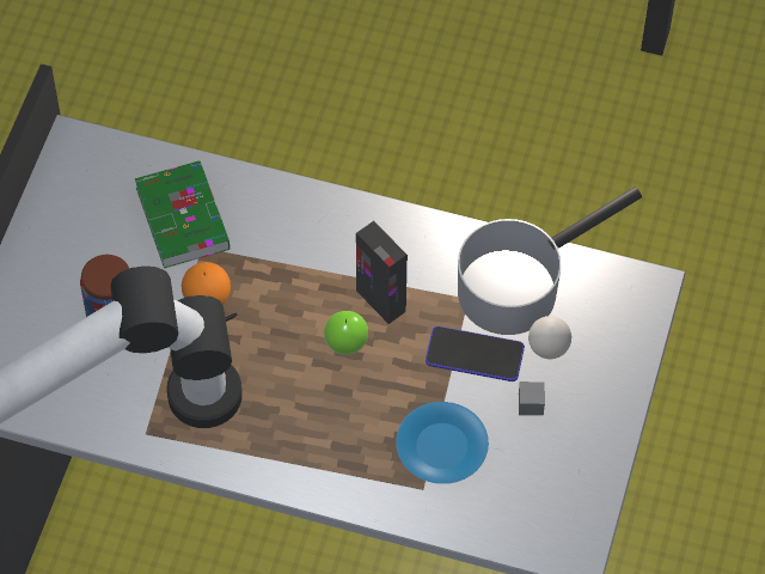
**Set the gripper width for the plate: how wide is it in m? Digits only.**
0.15

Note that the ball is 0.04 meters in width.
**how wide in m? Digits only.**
0.04

